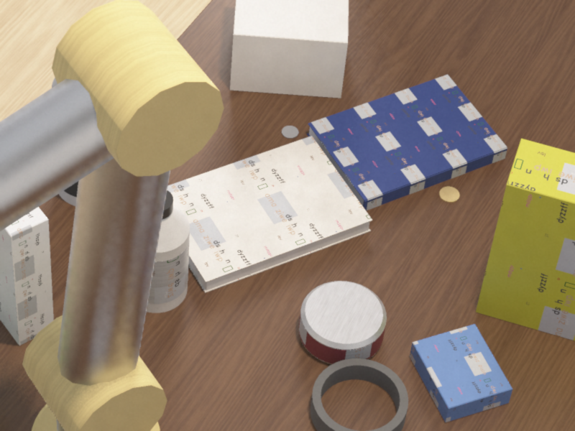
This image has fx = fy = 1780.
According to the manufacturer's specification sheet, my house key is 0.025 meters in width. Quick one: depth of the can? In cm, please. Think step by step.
True size ~ 8.5 cm
Edges: (299, 322), (385, 322)
Size in pixels = 385 - 299 = 86 px
Depth = focal length * true size / size in pixels = 1780 * 8.5 / 86 = 175.9 cm
